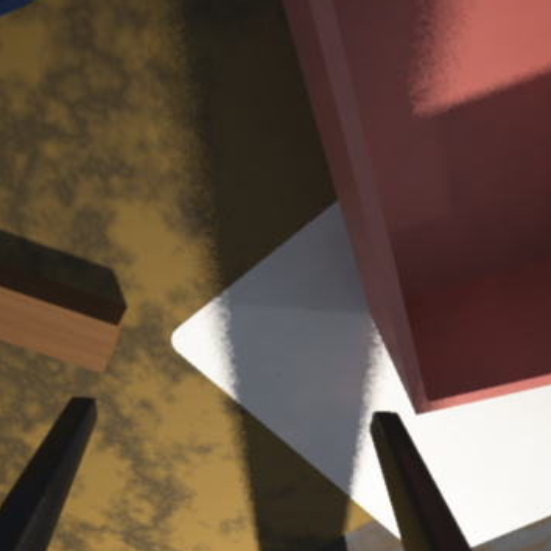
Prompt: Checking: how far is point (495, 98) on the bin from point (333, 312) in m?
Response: 0.11

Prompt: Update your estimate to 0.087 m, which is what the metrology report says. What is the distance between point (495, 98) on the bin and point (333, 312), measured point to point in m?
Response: 0.087

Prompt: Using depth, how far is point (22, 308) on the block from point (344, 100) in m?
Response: 0.131

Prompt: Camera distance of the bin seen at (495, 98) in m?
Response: 0.131

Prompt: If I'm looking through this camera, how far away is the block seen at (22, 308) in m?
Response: 0.144

